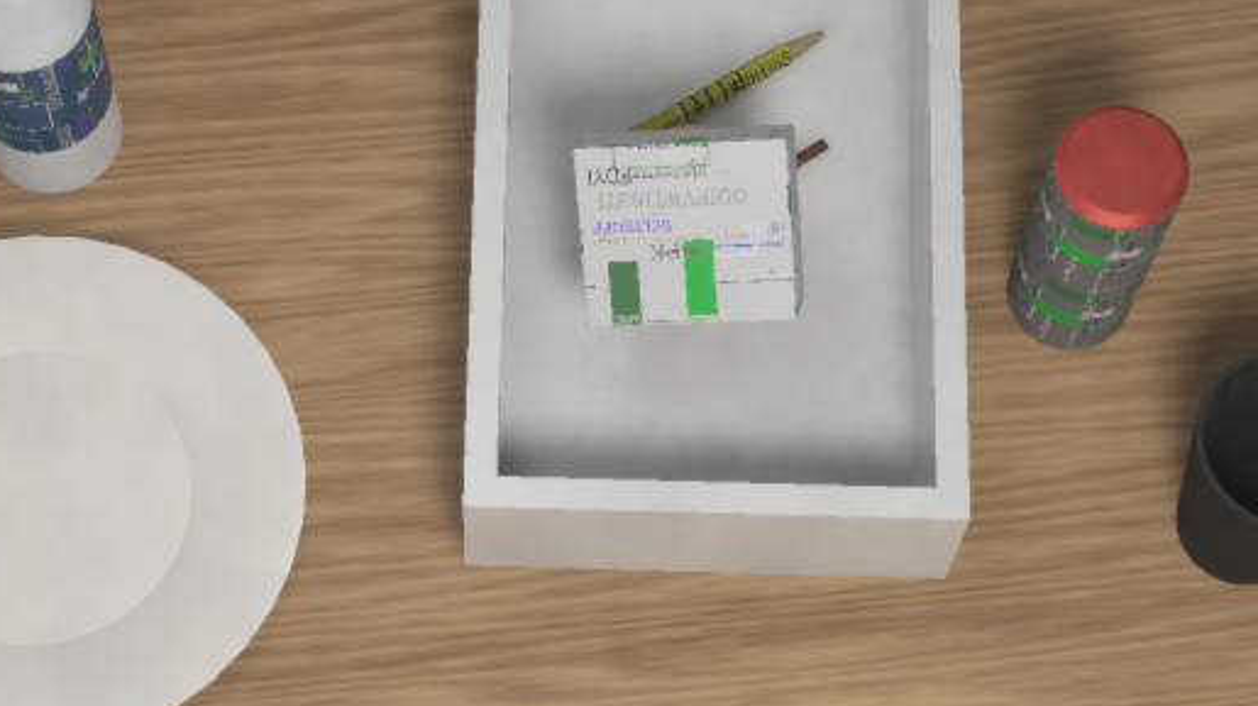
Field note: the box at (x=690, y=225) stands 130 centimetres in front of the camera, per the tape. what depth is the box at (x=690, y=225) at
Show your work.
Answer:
Distance from the camera = 130.0 cm (from the question)
There's nothing to calculate: the depth is 130.0 cm.
